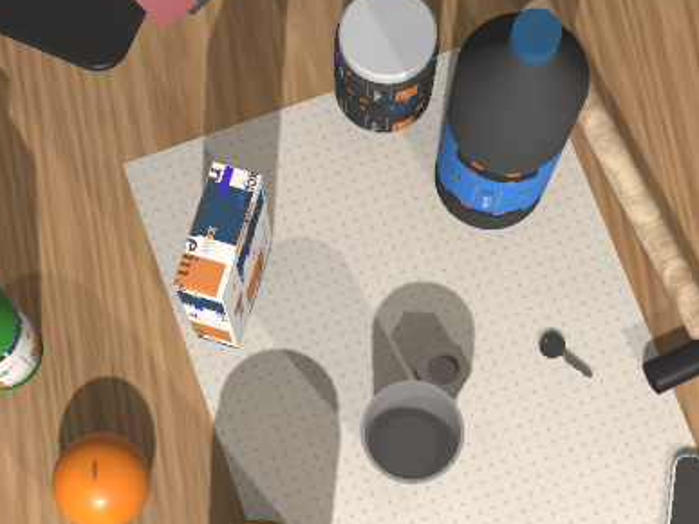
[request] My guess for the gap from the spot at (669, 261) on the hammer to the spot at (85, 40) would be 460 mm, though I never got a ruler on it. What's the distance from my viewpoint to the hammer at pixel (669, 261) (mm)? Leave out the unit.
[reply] 1252
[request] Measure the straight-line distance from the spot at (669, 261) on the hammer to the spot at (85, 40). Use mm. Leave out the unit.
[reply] 491
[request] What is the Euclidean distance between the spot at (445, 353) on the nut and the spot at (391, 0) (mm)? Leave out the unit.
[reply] 267
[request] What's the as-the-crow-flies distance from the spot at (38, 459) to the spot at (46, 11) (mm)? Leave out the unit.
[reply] 359
